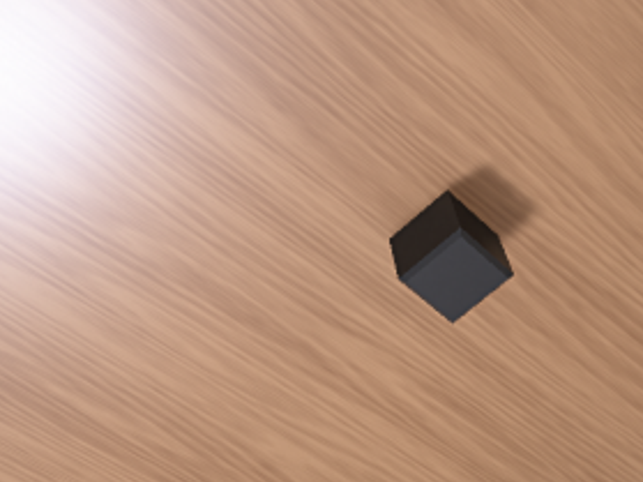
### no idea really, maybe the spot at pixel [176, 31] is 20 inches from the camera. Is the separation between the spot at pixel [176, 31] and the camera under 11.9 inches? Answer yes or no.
yes

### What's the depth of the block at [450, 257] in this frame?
Close to 9.6 inches.

